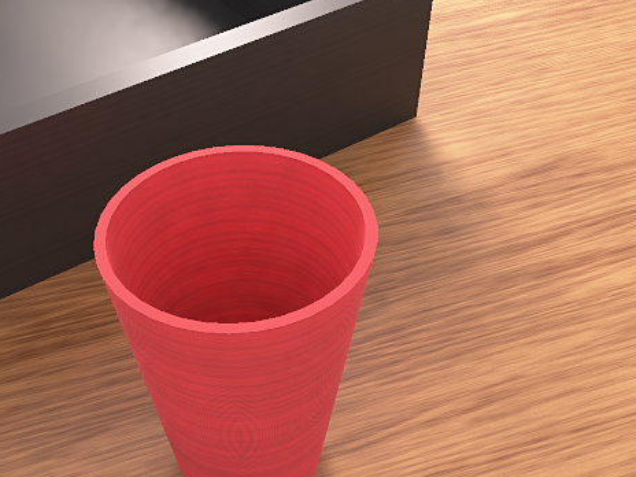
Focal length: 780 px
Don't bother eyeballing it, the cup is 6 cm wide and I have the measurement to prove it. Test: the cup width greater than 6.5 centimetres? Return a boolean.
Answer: false
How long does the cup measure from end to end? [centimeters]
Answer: 9.1 centimetres end to end.
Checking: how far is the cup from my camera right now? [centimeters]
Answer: 22.7 centimetres.
